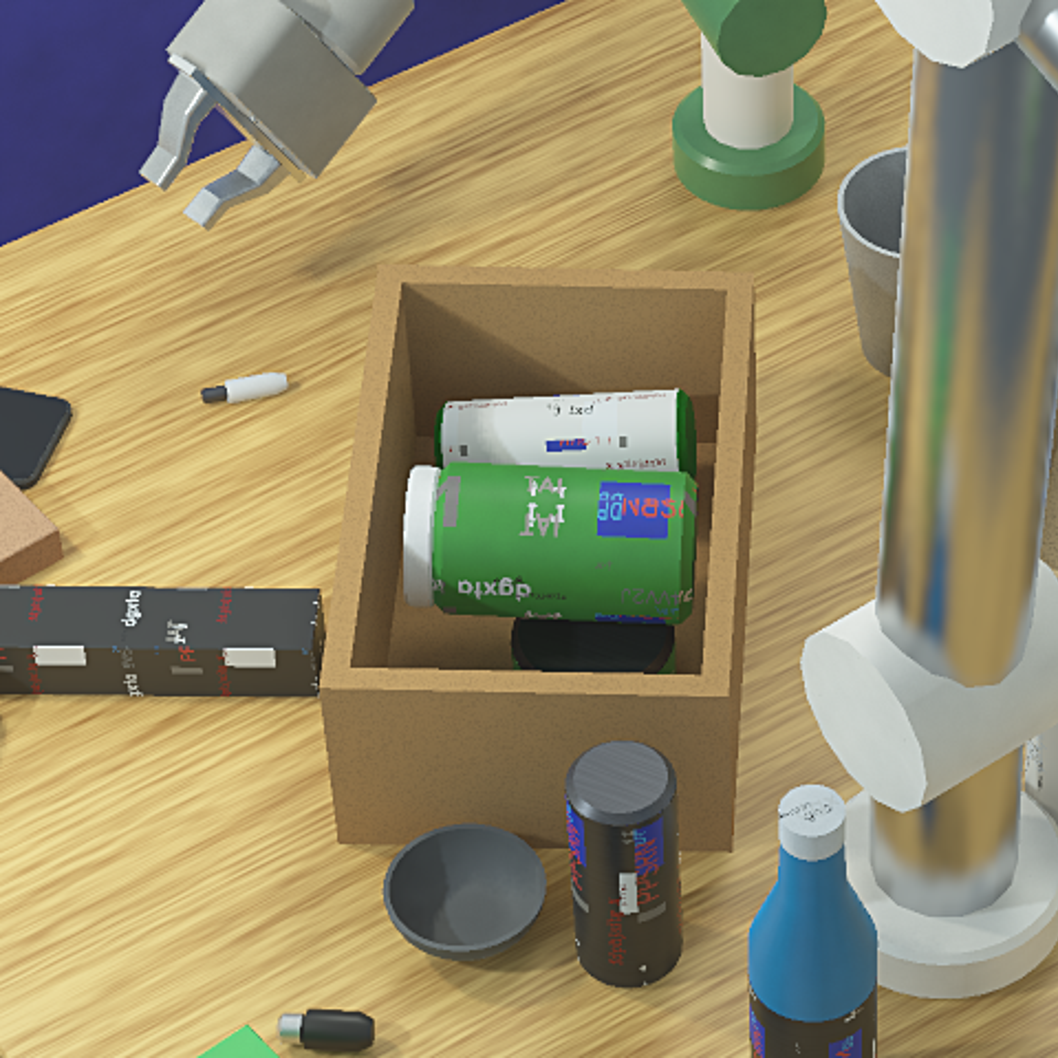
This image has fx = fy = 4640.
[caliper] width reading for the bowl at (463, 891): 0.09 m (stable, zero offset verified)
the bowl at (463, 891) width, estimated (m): 0.09
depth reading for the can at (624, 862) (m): 2.5
